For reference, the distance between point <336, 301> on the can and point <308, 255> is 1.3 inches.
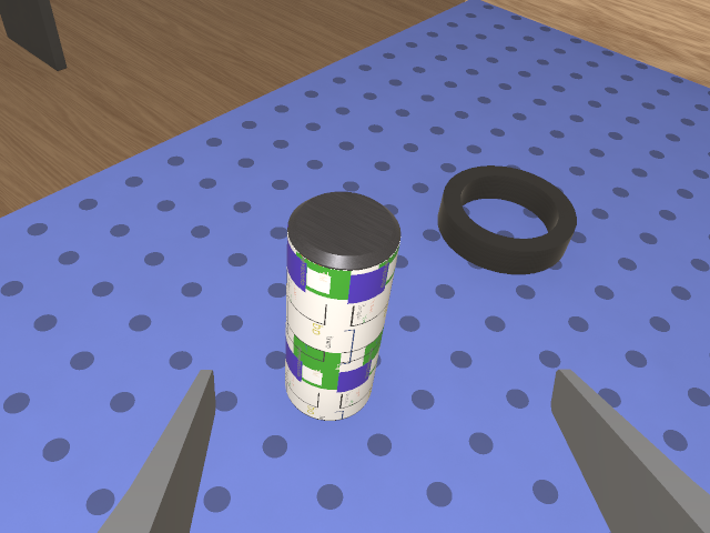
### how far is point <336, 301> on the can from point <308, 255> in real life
1.3 inches

